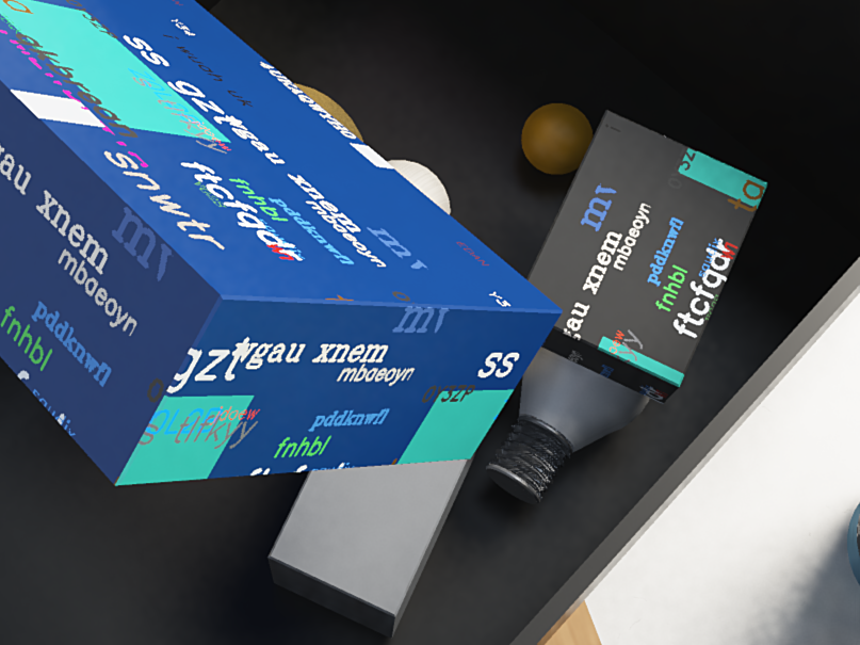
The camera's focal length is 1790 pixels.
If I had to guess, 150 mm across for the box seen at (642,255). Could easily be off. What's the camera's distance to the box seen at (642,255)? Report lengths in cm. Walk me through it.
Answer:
Real size ≈ 6.7 cm
Edges: (554, 220), (718, 295)
Size in the image = √((718 - 554)² + (295 - 220)²) = 180 px
Distance from the camera = focal length × real size / size in the image = 1790 × 6.7 / 180 = 66.6 cm
